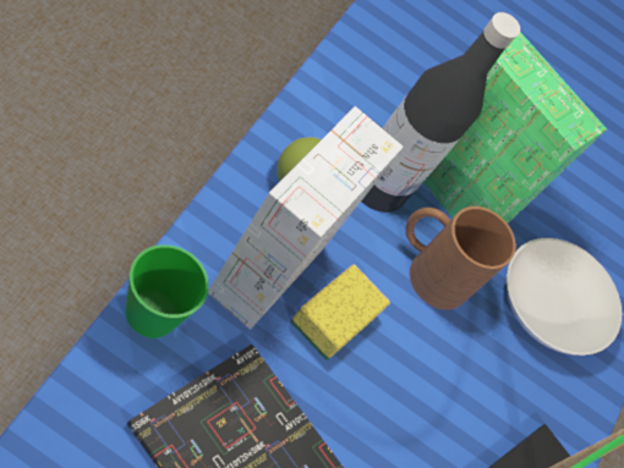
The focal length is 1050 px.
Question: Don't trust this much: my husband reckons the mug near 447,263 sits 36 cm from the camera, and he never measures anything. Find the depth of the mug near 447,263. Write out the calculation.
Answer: Physical span ≈ 11.3 cm
Opposite edges: (413, 259), (511, 256)
Span in pixels = √((511 - 413)² + (259 - 256)²) = 98 px
Depth = focal length × physical span / span in pixels = 1050 × 11.3 / 98 = 121.1 cm
